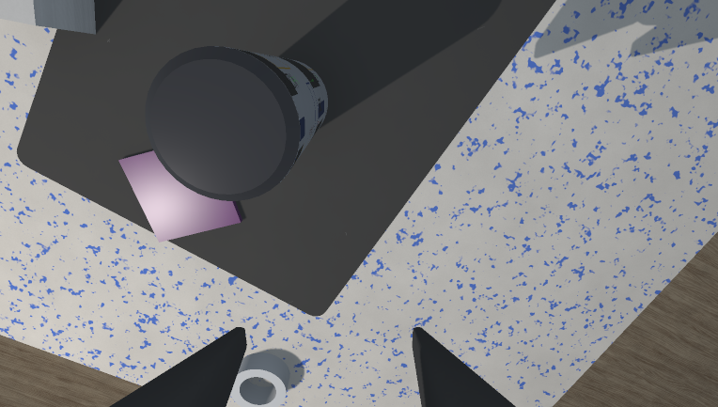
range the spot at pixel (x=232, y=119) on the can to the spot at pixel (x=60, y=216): 25 cm.
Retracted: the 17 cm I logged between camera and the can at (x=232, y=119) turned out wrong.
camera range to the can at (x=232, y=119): 12 cm.
